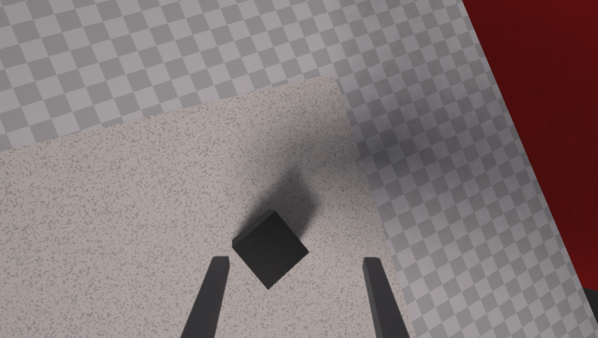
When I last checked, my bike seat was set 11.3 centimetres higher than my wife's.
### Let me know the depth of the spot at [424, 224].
25.5 centimetres

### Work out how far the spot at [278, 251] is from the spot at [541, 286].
24.2 centimetres

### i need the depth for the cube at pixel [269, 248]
19.4 centimetres

